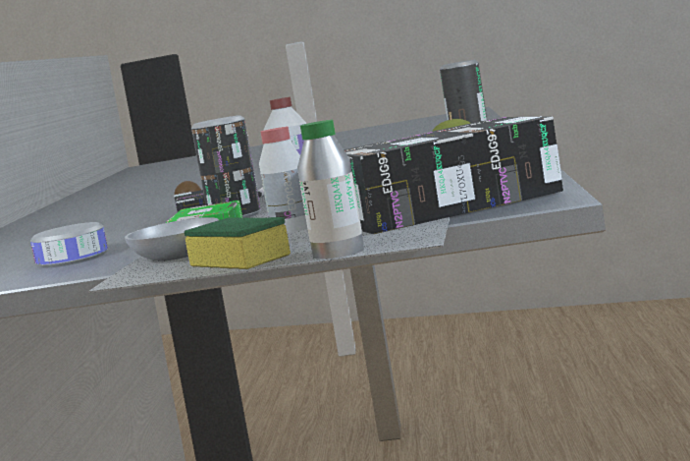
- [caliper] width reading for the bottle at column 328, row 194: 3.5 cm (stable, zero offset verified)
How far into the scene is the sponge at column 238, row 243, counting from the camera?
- 73.5 cm
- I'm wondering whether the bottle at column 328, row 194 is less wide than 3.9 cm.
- yes
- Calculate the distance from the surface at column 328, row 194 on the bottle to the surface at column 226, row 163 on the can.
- 26.8 cm
